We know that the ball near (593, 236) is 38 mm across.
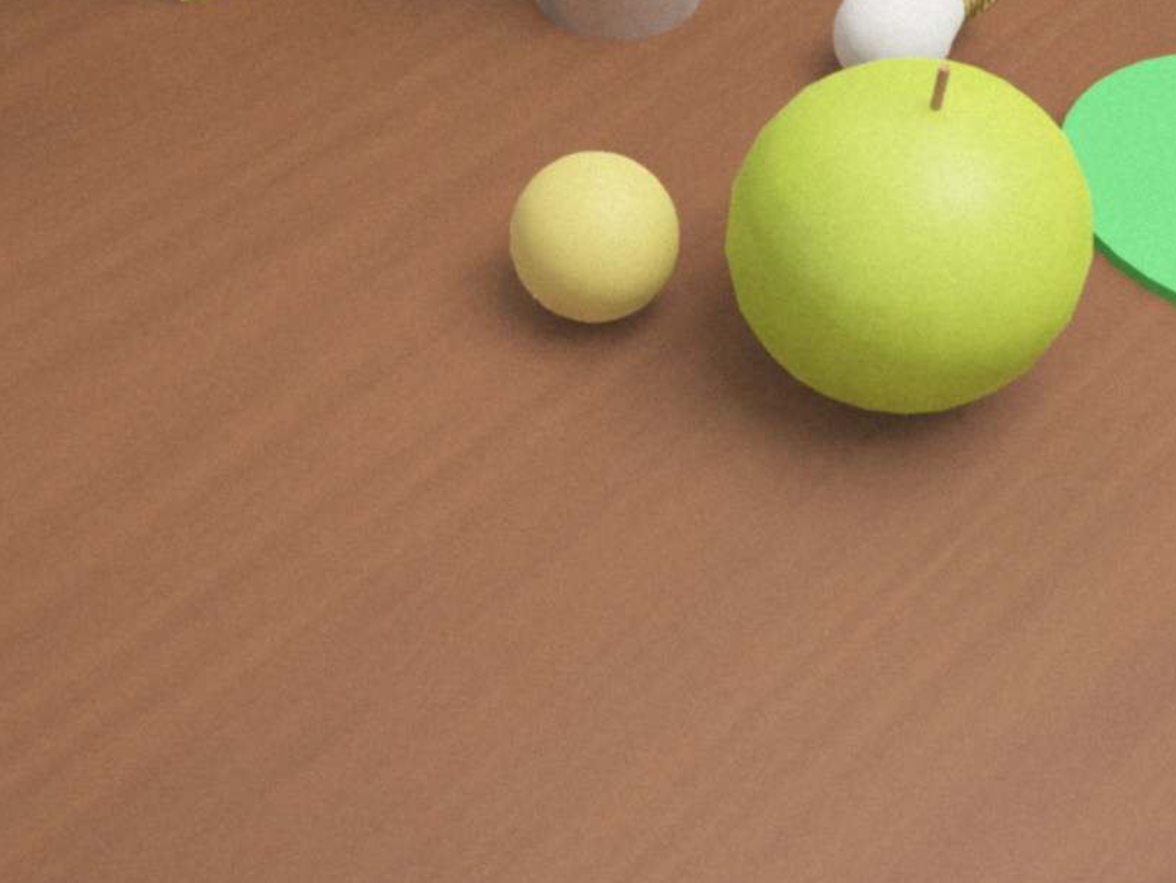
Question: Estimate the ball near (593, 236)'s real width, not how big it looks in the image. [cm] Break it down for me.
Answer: Actual size ≈ 3.8 cm (as stated)
No estimate is needed, so the answer is 3.8 cm.
